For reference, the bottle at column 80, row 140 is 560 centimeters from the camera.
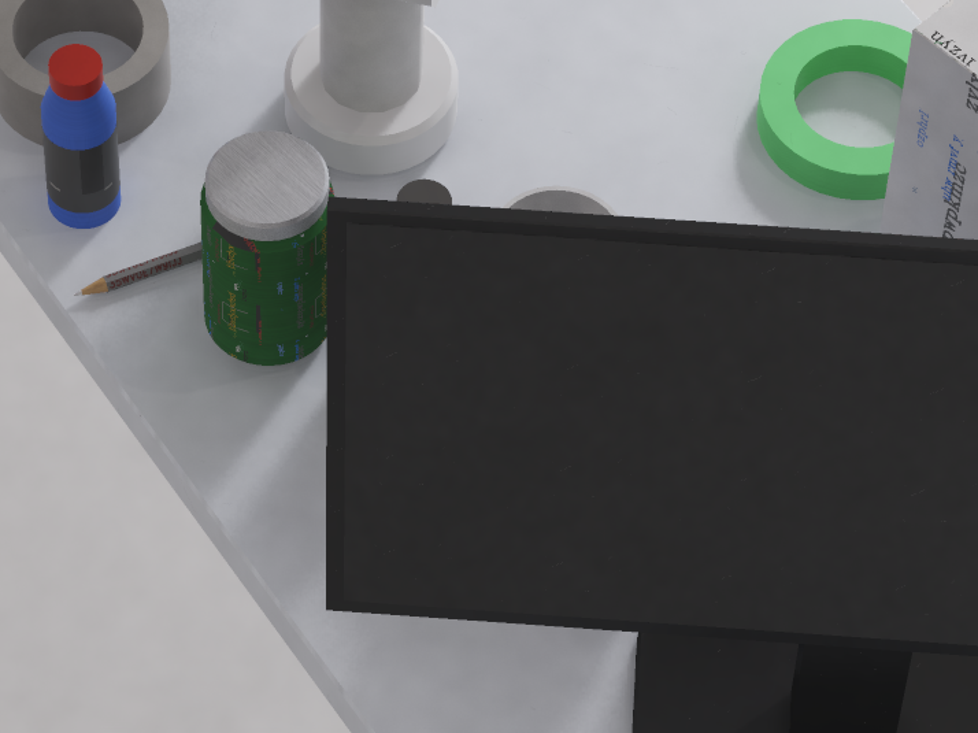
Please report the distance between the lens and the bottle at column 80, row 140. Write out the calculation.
Distance ≈ 560.0 cm (given)
There's nothing to calculate: the depth is 560.0 cm.
